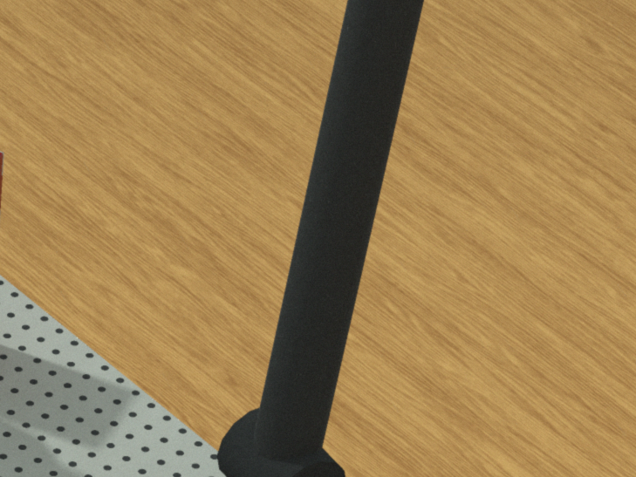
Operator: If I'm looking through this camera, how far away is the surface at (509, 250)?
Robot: ~4.68m
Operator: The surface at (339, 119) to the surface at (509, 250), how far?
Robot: ~2.06m
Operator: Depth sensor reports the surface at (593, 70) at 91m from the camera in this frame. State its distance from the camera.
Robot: It looks closer to 4.96m, so I'd double-check that 91m.
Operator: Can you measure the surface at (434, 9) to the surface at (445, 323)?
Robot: ~0.57m
